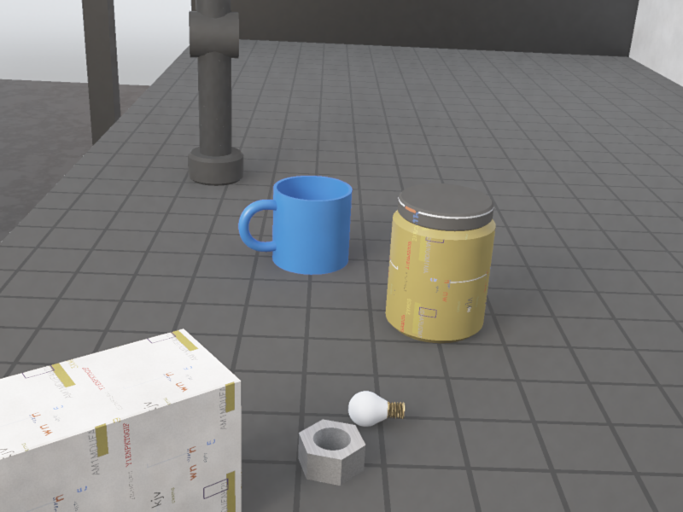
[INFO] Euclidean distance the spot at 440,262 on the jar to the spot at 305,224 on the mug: 17.6 cm
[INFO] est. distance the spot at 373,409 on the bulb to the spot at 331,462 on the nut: 6.5 cm
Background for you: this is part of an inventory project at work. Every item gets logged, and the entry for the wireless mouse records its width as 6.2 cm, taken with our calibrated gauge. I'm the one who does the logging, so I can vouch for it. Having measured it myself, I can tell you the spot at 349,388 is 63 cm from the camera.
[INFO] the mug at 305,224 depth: 79.5 cm
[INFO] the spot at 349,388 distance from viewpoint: 63 cm
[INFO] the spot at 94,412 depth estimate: 41.9 cm
